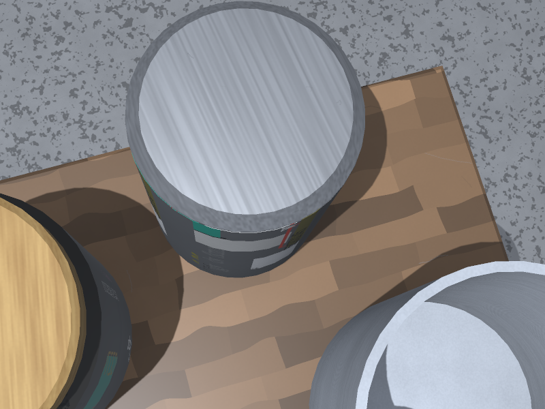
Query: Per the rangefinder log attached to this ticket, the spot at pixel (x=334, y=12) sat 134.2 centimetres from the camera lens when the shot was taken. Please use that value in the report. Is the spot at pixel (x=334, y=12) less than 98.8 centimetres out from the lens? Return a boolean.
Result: false
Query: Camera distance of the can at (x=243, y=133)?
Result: That's 22.5 centimetres.
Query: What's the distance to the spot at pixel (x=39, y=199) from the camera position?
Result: It's 34.1 centimetres away.
